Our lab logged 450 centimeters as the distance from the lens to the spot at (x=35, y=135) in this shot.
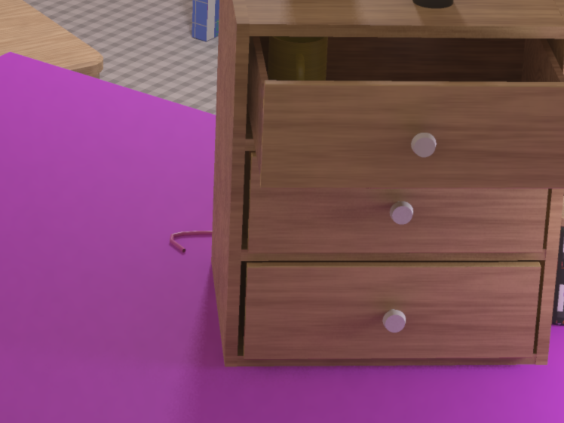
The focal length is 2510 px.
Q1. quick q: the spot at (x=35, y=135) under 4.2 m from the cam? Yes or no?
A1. No.

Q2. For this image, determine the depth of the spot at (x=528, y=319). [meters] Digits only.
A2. 3.75

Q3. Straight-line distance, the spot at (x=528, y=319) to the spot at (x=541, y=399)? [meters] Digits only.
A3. 0.13

